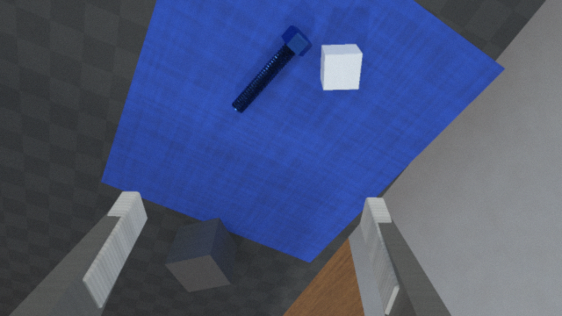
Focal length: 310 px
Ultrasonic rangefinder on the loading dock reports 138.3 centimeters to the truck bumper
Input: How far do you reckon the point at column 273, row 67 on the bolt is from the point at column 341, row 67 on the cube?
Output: 5 centimeters
